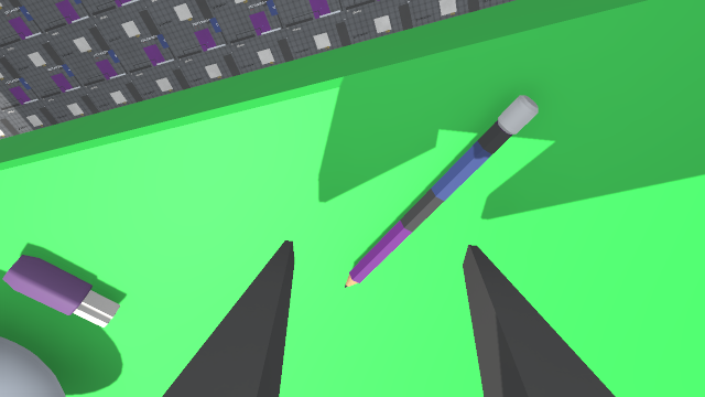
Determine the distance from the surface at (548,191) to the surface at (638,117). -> 3.3 centimeters
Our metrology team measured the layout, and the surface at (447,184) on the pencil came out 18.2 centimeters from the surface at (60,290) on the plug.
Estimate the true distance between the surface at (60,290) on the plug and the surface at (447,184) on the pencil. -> 18.2 centimeters
